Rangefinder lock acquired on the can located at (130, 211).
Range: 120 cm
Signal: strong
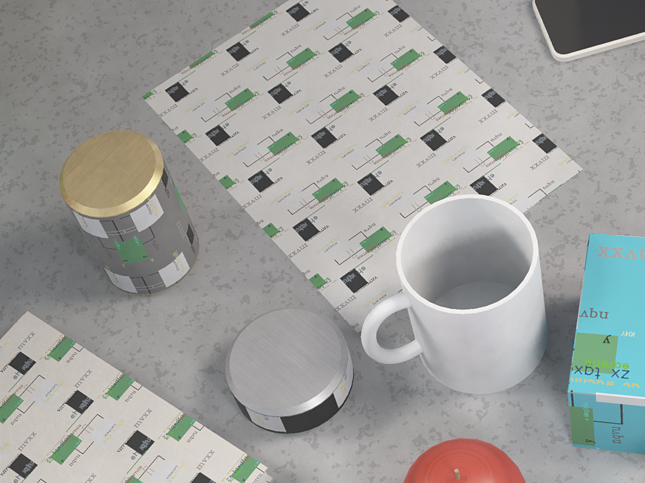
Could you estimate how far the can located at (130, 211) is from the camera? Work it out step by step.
Distance from the camera = 120.0 cm (as stated)
Answer: 120.0 cm
